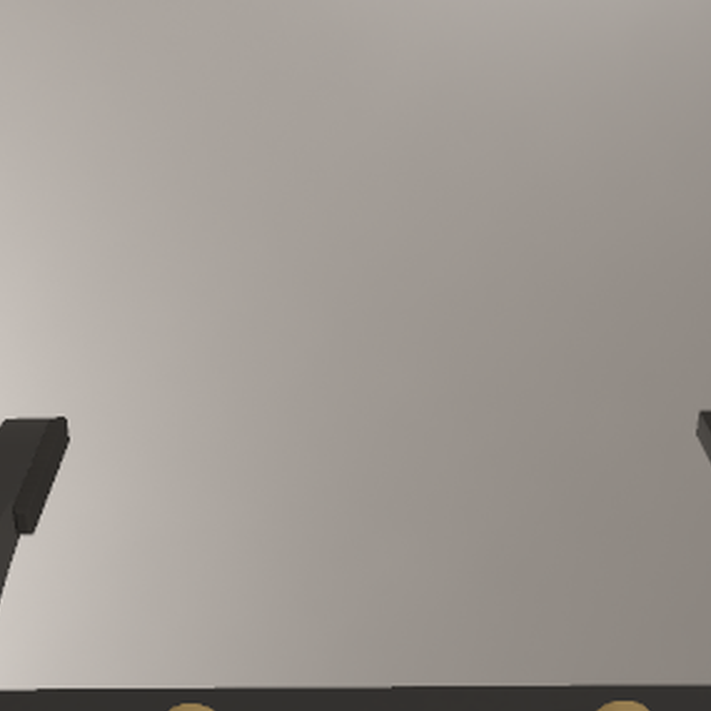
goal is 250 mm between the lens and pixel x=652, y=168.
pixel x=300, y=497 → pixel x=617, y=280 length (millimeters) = 93
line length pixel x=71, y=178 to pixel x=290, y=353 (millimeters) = 63
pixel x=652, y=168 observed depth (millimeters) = 266
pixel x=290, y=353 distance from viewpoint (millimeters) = 255
